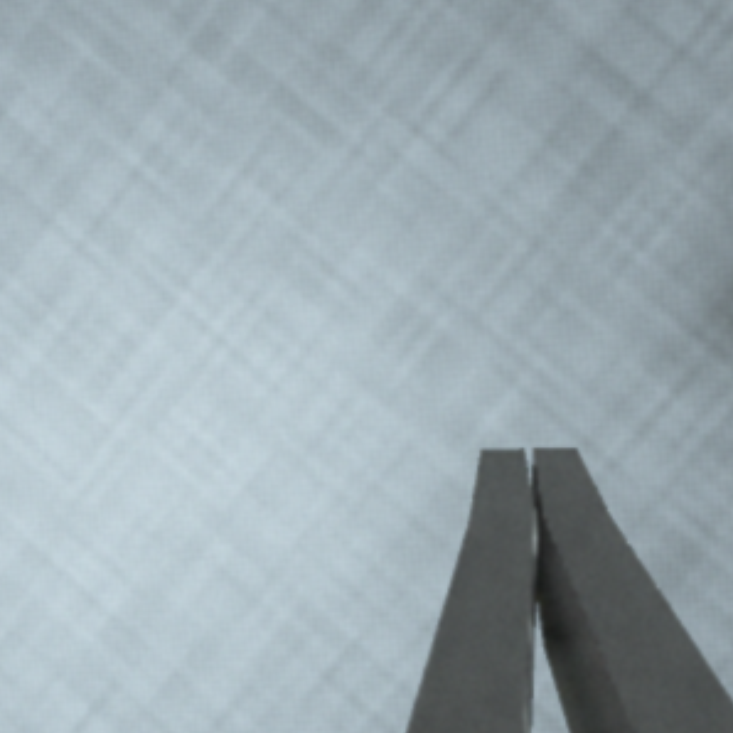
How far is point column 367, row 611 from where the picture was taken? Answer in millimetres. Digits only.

223

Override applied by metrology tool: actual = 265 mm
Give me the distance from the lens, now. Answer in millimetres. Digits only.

265

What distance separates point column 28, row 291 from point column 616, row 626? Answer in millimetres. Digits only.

208

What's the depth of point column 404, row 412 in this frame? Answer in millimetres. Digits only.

253

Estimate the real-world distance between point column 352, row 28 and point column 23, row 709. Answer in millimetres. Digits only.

216

